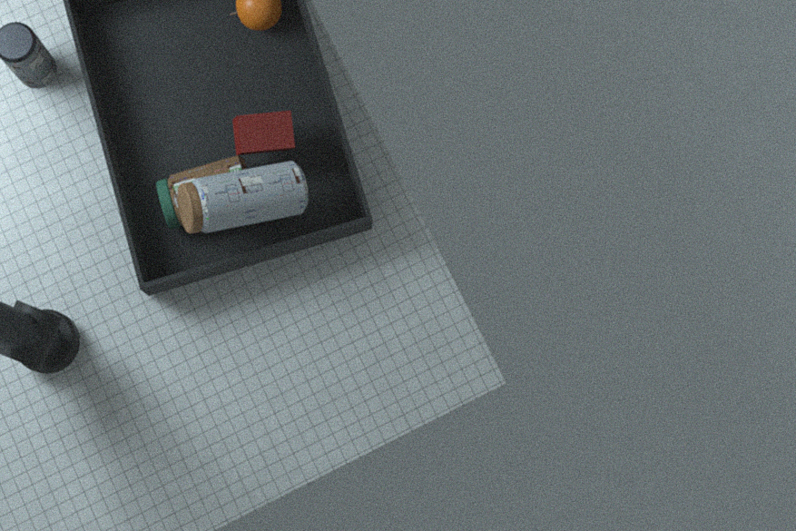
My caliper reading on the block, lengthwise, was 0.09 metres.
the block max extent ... 0.09 metres
